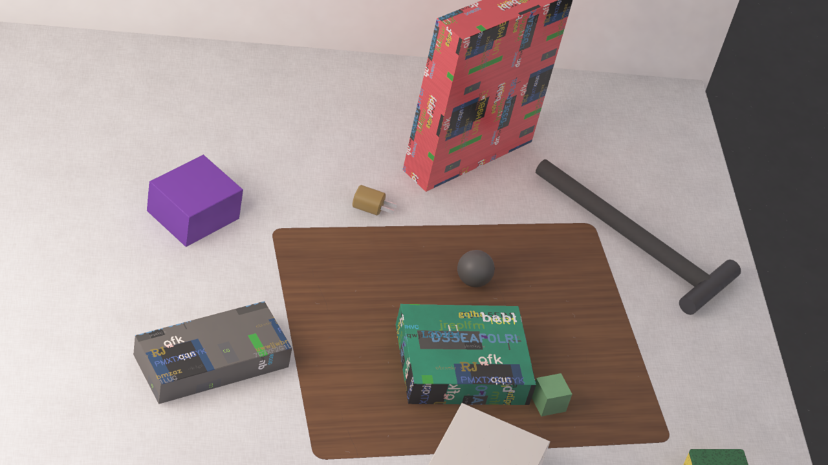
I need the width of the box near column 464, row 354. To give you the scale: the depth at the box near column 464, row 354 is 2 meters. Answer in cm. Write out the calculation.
Depth ≈ 200.0 cm (as stated)
Edges: (400, 354), (528, 355)
Size in the image = √((528 - 400)² + (355 - 354)²) = 128 px
Focal length ≈ 1770 px
True size = depth · size in the image / focal length = 200.0 · 128 / 1770 = 14.5 cm
